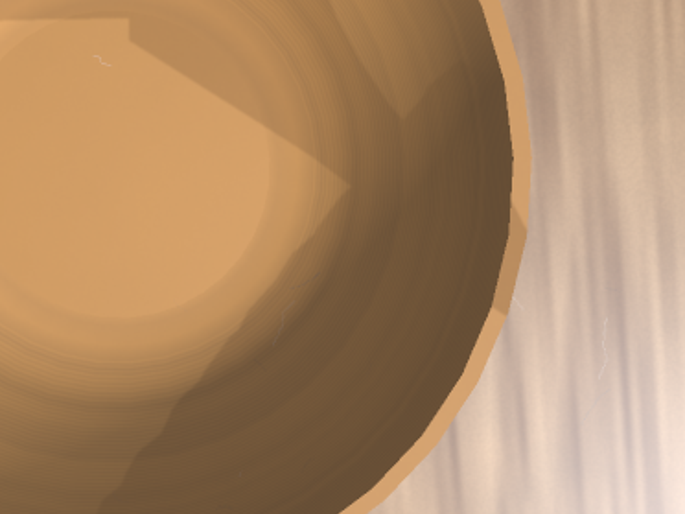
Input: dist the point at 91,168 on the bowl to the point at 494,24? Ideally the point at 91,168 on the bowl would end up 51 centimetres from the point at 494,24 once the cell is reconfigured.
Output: 8.6 centimetres
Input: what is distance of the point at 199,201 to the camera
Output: 18.1 centimetres
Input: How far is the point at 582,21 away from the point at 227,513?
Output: 12.1 centimetres
